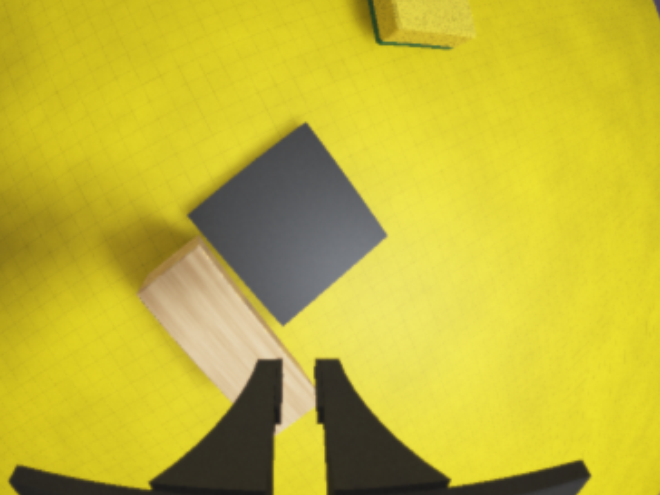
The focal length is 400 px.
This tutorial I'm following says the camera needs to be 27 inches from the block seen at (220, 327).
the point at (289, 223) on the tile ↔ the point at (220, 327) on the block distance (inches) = 3
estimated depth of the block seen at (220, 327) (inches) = 7
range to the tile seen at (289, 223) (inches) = 9
